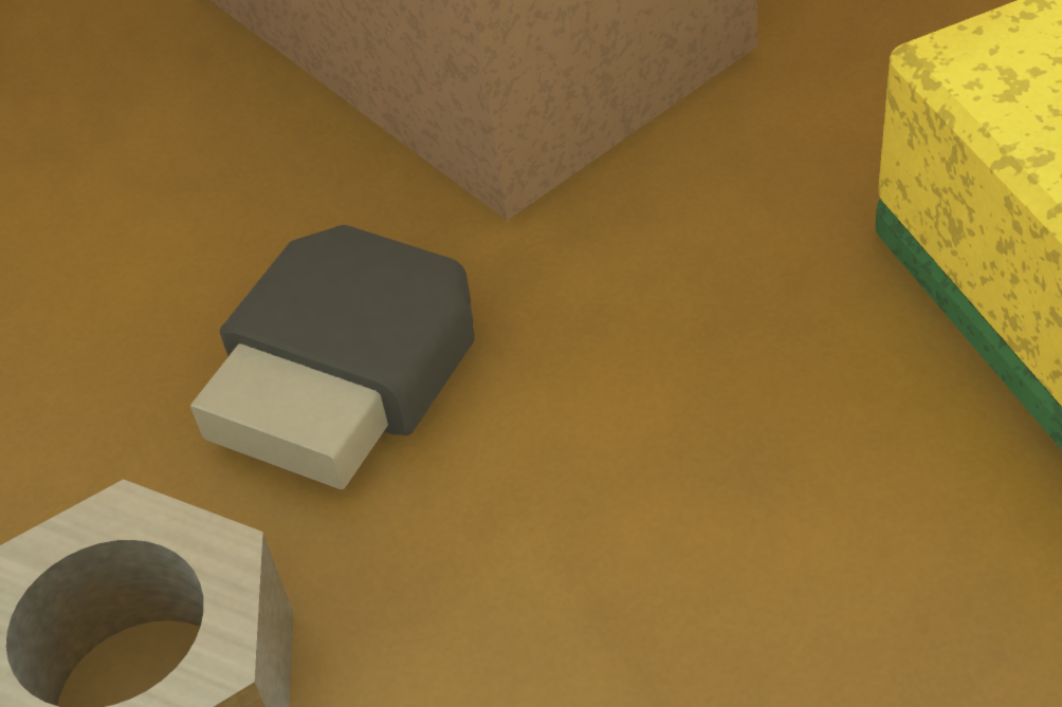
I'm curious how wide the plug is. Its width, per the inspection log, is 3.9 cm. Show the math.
Physical span ≈ 3.9 cm (given)
No estimate is needed, so the answer is 3.9 cm.
